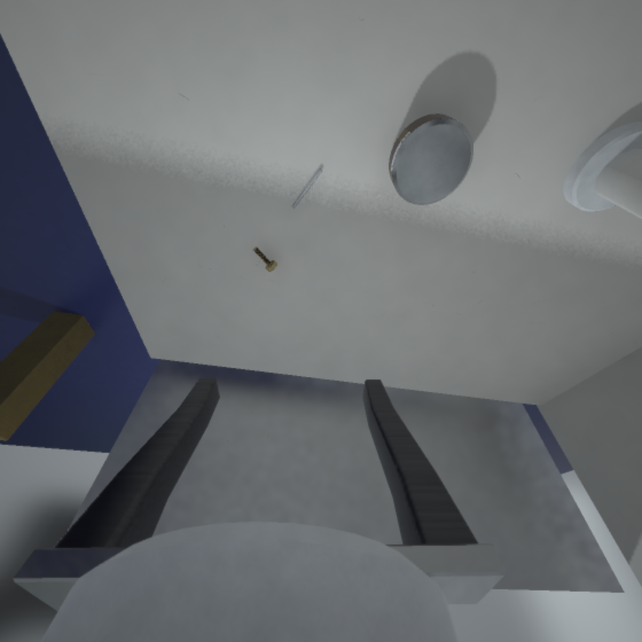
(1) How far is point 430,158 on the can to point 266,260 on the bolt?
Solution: 24.9 cm
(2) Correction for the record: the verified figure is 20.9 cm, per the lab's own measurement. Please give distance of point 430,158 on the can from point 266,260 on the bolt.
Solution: 20.9 cm
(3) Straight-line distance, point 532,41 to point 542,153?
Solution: 9.1 cm
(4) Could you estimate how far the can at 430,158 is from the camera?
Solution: 23.8 cm
